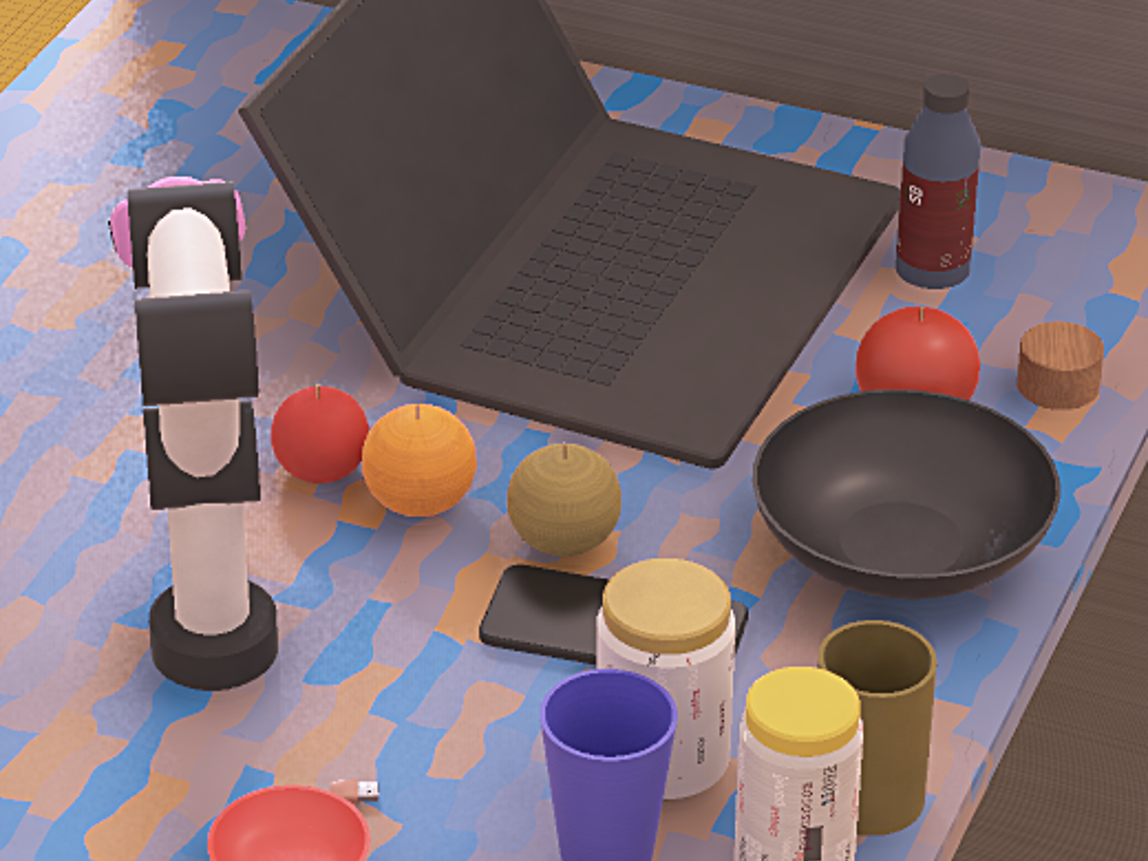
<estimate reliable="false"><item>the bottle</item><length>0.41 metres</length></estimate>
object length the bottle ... 0.16 metres
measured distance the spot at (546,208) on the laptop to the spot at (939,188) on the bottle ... 0.29 metres
